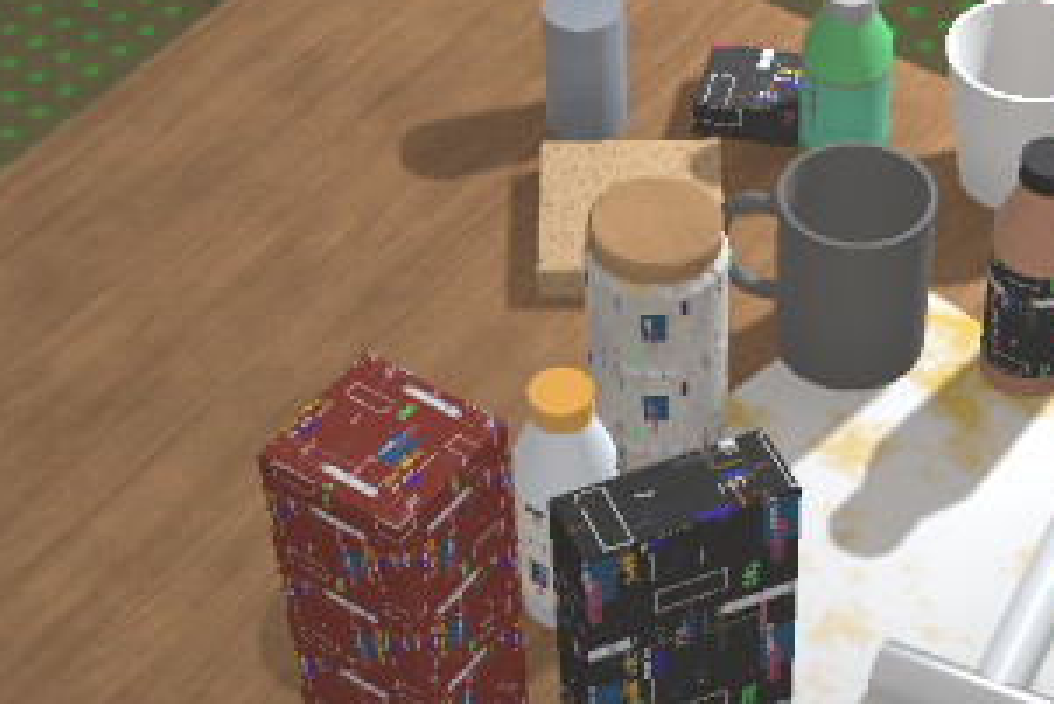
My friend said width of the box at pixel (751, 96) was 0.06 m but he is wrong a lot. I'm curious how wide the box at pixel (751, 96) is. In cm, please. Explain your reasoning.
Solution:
Depth ≈ 148.4 cm
Endpoints: (703, 88), (800, 100)
Size in the image = √((800 - 703)² + (100 - 88)²) = 98 px
Focal length ≈ 2590 px
Physical size = depth × size in the image / focal length = 148.4 × 98 / 2590 = 5.6 cm
